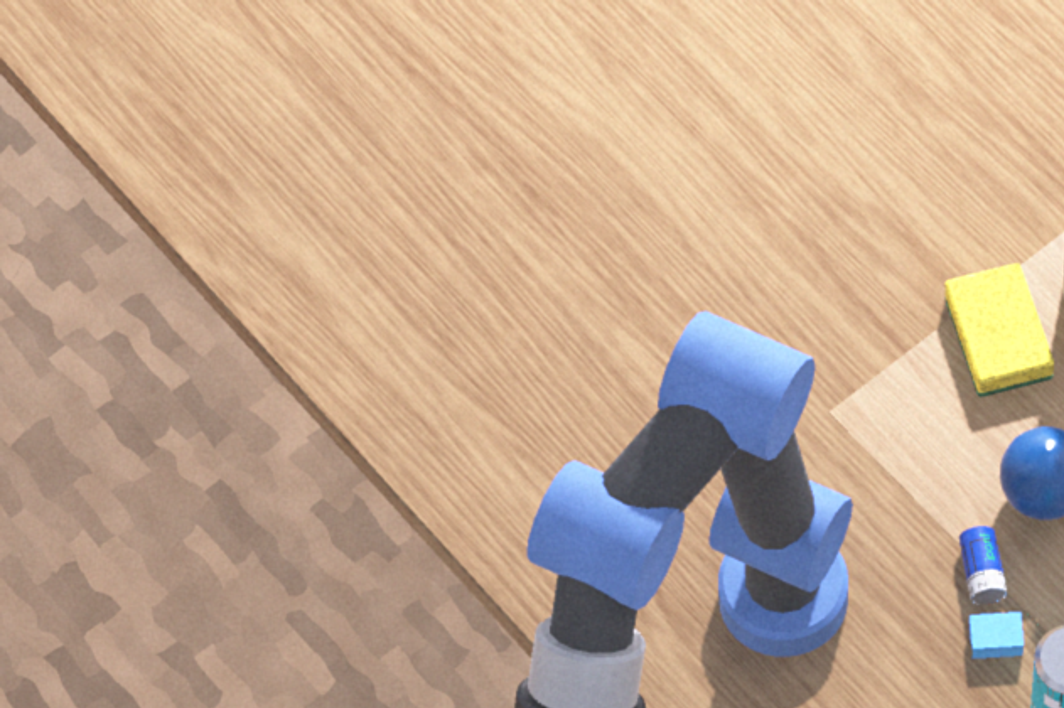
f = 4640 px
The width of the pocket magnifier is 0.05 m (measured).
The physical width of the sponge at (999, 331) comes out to 0.06 m.
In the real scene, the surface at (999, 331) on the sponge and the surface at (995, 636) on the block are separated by 0.24 m, point to point.
